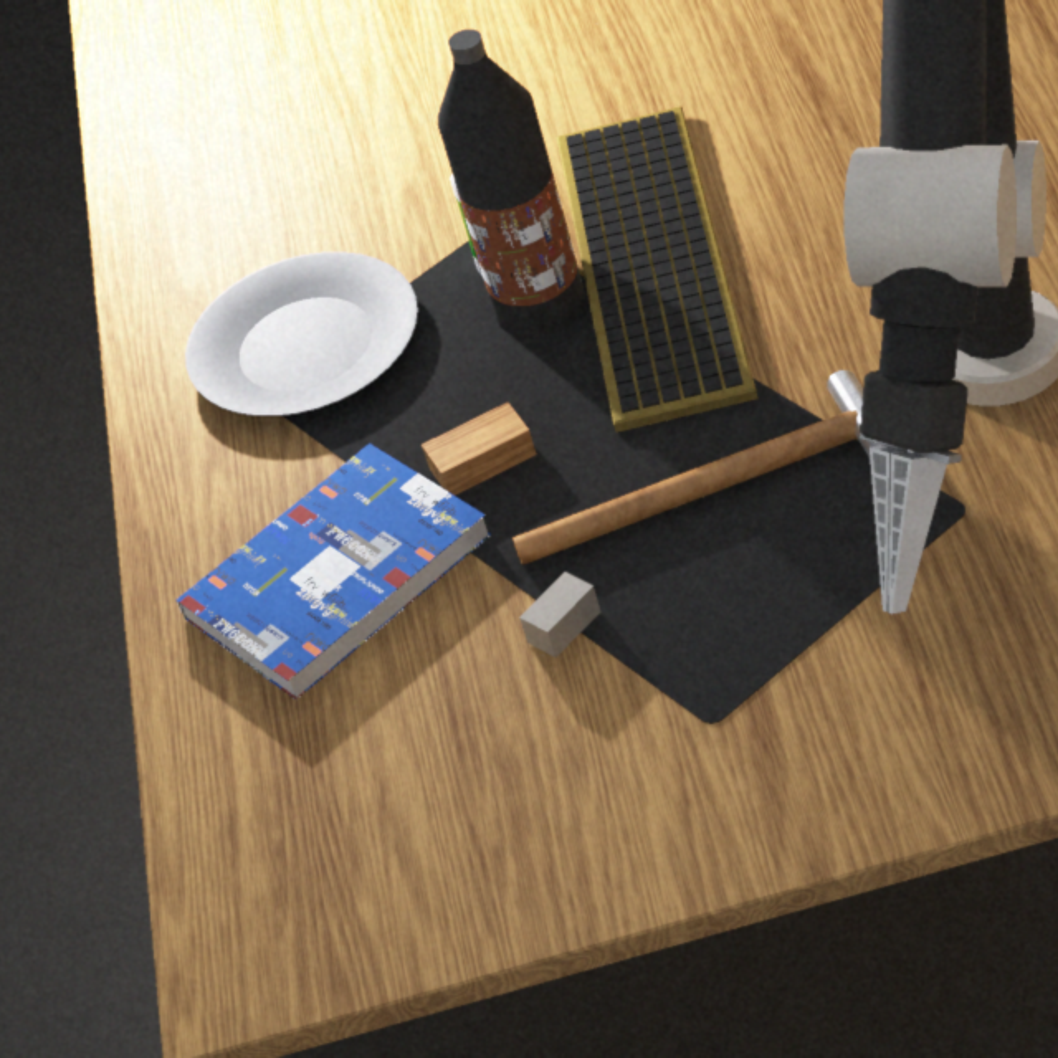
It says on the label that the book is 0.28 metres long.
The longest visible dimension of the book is 0.28 metres.
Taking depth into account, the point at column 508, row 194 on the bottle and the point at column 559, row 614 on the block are 0.49 metres apart.
